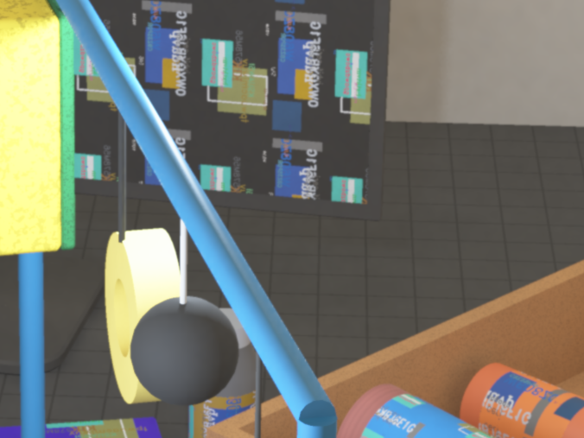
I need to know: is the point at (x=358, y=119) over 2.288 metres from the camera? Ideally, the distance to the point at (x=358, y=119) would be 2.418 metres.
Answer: no
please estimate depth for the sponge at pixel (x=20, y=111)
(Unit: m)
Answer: 1.215 metres
